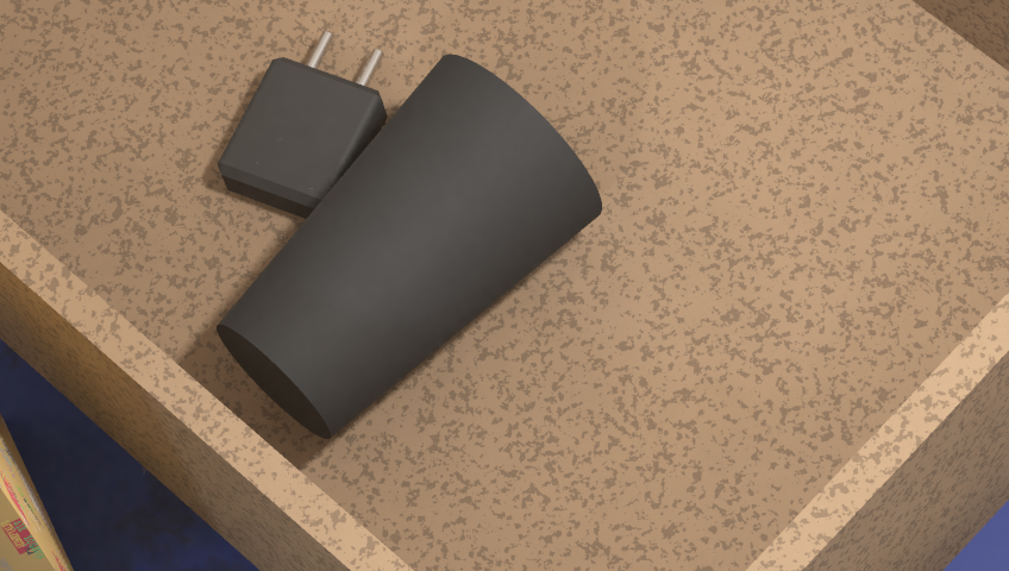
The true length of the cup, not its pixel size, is 12.5 centimeters.
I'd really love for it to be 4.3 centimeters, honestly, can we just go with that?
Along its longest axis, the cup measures 12.5 centimeters.
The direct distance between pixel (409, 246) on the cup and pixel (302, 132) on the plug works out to 9.2 centimeters.
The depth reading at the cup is 108.5 centimeters.
